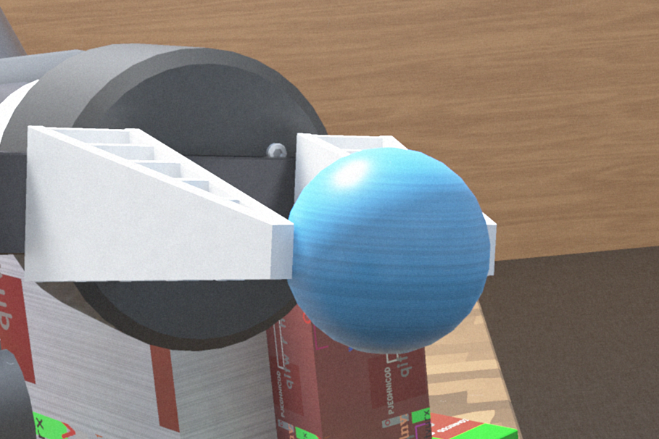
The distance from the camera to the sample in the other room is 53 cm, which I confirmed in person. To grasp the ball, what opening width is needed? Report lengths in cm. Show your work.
Distance: about 32.7 cm
Opposite edges: (293, 248), (489, 253)
Size in the image = sqrt((489 - 293)^2 + (253 - 248)^2) = 196 px
Focal length: about 1750 px
Real size = distance * size in the image / focal length = 32.7 * 196 / 1750 = 3.7 cm
